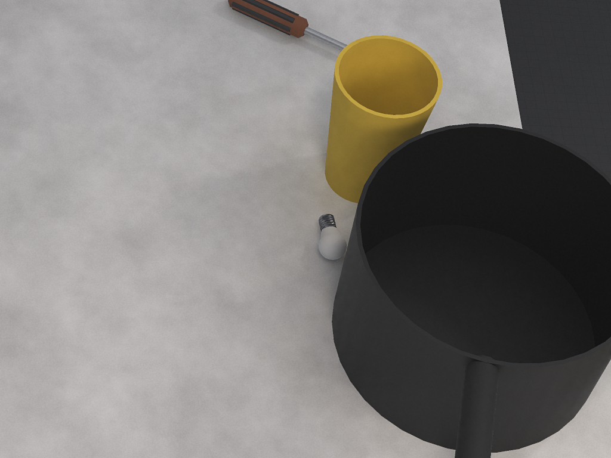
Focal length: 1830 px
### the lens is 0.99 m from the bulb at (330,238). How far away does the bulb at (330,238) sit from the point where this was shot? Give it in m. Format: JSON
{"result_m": 0.99}

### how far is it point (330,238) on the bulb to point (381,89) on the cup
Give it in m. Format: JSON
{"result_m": 0.09}

